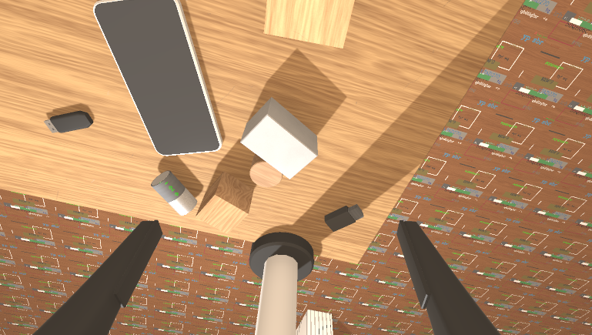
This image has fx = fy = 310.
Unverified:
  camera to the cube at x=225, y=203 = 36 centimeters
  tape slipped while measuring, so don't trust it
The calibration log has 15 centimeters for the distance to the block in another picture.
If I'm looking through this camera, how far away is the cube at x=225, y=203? ~33.6 centimeters
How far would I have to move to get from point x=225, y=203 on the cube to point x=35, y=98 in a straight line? ~21.8 centimeters
